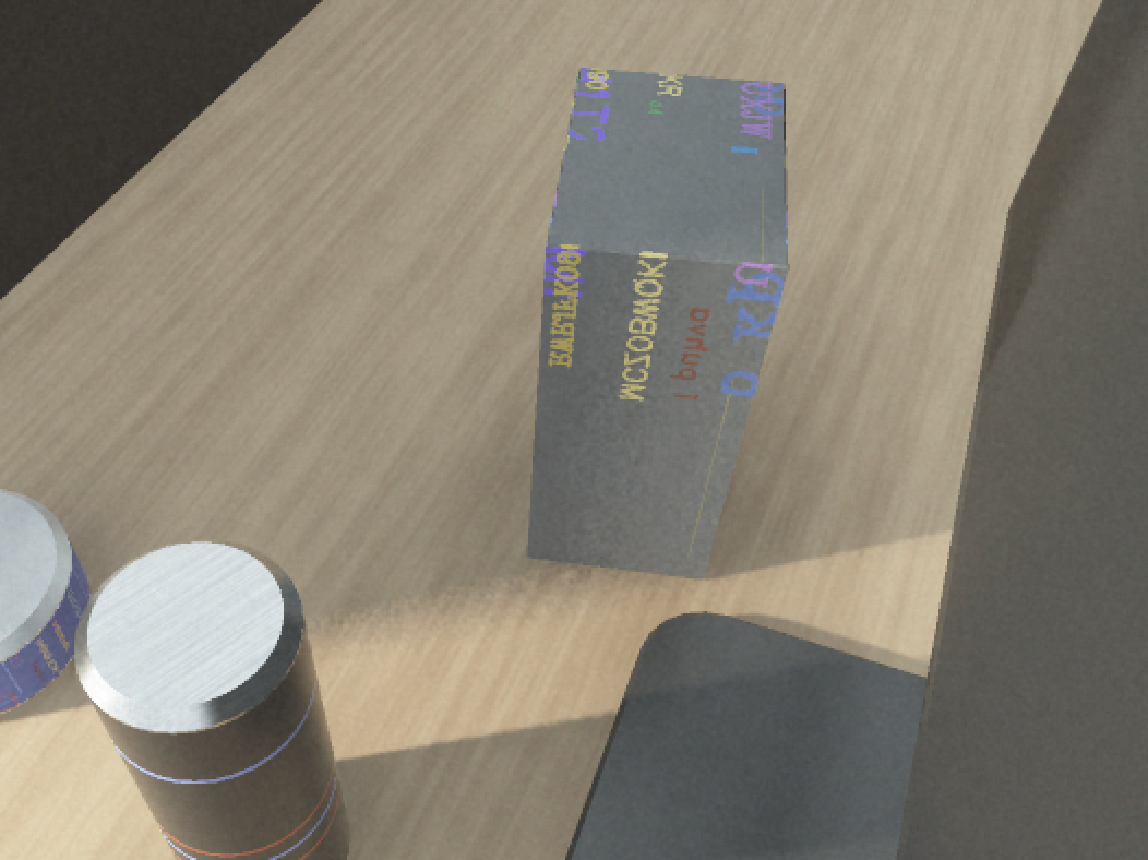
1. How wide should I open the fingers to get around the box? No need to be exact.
0.07 meters.
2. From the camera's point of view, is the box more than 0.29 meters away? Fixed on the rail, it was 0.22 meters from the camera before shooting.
No.
